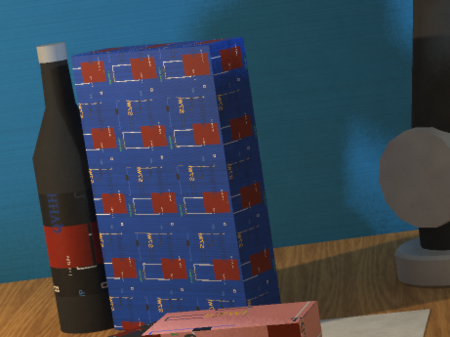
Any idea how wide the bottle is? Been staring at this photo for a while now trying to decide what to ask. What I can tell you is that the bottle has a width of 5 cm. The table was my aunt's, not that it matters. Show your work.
True size ≈ 5.0 cm (as stated)
So the width is 5.0 cm.
